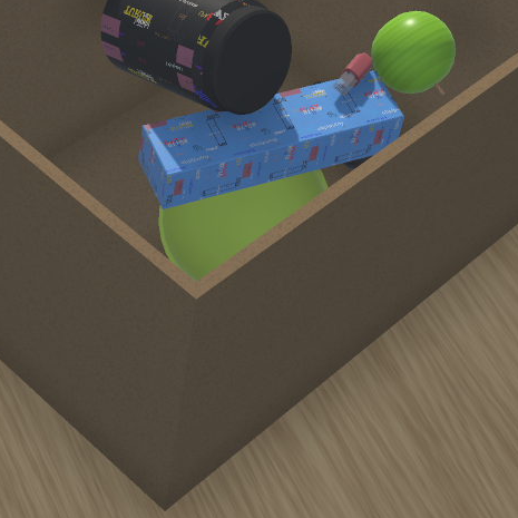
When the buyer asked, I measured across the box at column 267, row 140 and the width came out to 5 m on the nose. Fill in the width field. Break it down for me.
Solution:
5 m can't be right, so I'll go by the picture.
Distance from the camera ≈ 118.9 cm
Edge pixels: (263, 107), (281, 178)
Span in the image = √((281 - 263)² + (178 - 107)²) = 73 px
Focal length ≈ 1660 px
Real span = distance from the camera × span in the image / focal length = 118.9 × 73 / 1660 = 5.2 cm
